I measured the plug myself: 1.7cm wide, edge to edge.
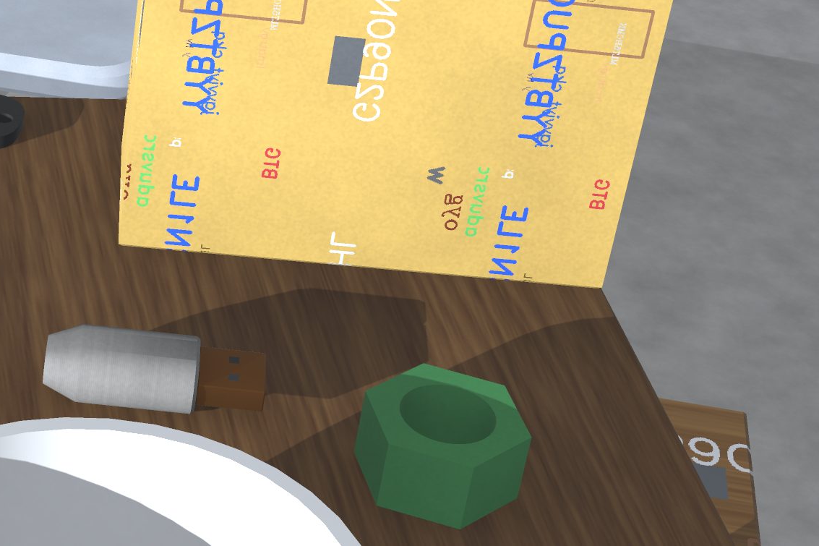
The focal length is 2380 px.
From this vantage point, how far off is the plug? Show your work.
Physical size ≈ 1.7 cm, as given
Edges: (151, 409), (159, 332)
Size in pixels = √((159 − 151)² + (409 − 332)²) = 77 px
Distance from the camera = focal length × physical size / size in pixels = 2380 × 1.7 / 77 = 52.5 cm
